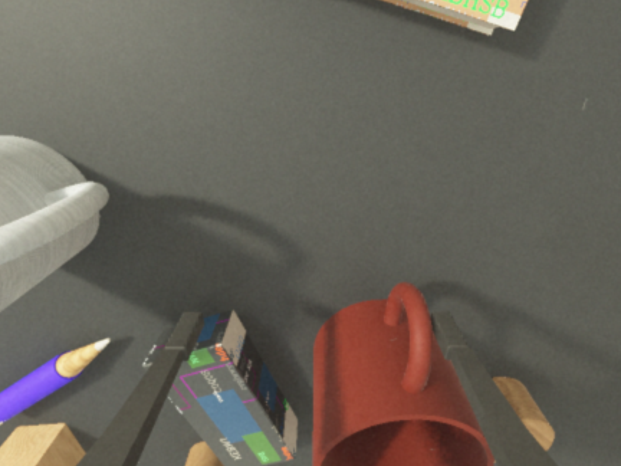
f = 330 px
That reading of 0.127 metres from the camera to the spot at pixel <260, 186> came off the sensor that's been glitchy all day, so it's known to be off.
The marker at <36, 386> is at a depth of 0.217 metres.
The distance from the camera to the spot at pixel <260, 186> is 0.174 metres.
